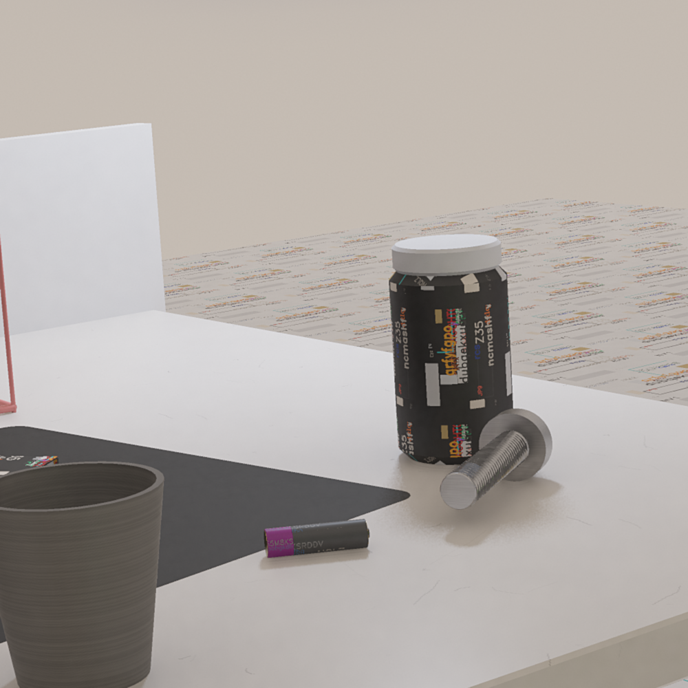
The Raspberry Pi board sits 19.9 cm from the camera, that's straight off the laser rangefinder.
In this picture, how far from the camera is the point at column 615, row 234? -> Maybe 633.9 cm.
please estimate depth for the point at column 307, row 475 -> I'd estimate 114.8 cm.
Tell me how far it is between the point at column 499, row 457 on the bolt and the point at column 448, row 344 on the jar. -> Estimated: 9.6 cm.
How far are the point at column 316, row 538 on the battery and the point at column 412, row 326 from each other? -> Estimated: 19 cm.
